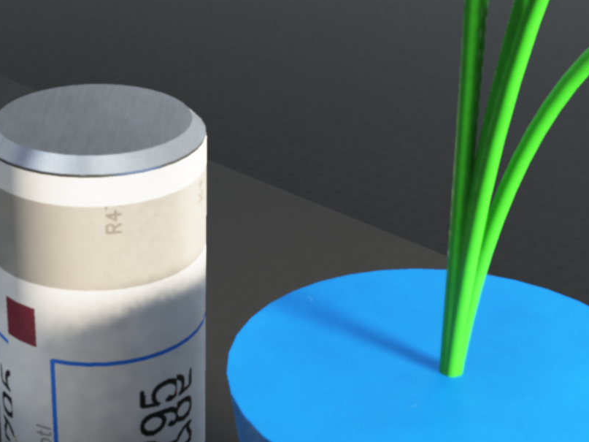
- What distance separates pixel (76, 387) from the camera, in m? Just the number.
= 0.419
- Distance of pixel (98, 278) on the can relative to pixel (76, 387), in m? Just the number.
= 0.037
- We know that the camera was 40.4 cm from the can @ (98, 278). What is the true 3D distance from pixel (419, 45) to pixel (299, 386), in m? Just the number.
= 3.305
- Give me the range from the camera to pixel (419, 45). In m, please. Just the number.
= 3.591
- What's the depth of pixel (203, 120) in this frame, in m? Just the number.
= 3.086
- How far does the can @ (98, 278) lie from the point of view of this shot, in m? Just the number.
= 0.404
